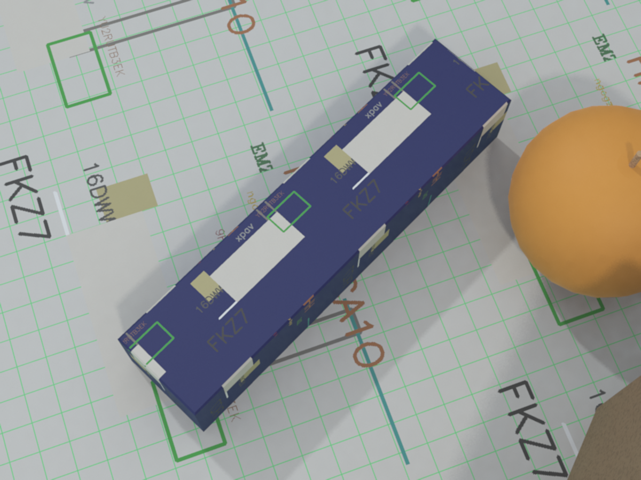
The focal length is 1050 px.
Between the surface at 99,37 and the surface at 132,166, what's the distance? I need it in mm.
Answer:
69
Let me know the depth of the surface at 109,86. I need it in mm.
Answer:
481
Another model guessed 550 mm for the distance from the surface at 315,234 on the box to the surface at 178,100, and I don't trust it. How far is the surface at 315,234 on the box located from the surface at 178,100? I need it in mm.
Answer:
107
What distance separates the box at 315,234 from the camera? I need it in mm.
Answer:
418
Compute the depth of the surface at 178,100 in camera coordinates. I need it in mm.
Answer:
479
